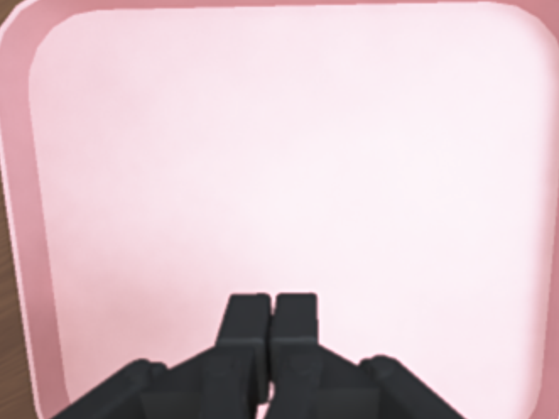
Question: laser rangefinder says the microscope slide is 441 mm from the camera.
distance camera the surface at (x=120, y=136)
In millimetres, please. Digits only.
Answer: 190

